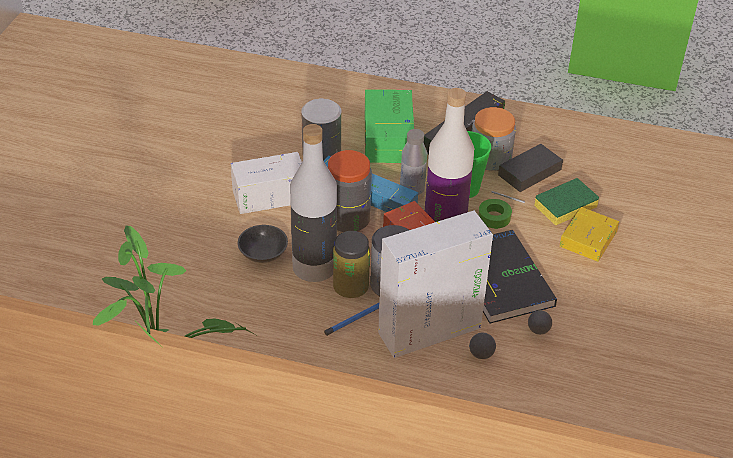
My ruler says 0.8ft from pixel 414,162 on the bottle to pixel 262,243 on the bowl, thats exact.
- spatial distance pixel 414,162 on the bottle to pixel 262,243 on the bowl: 0.8ft
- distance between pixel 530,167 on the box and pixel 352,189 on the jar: 1ft
